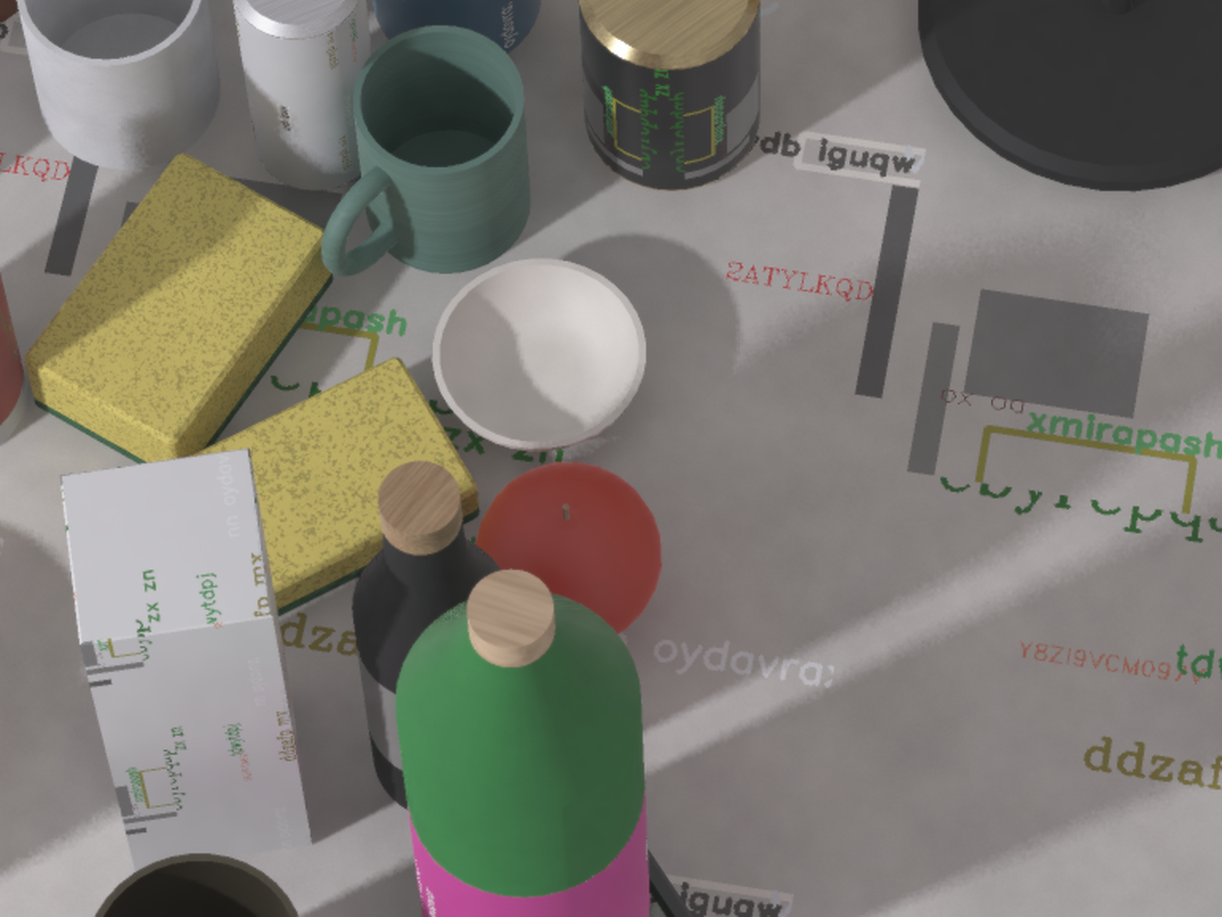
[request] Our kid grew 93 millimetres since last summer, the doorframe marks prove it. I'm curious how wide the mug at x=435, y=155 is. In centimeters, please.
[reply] 7 cm
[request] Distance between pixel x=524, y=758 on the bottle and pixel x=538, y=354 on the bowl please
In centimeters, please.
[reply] 38 cm
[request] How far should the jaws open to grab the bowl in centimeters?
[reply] 9 cm
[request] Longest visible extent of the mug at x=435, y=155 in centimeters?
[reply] 11 cm
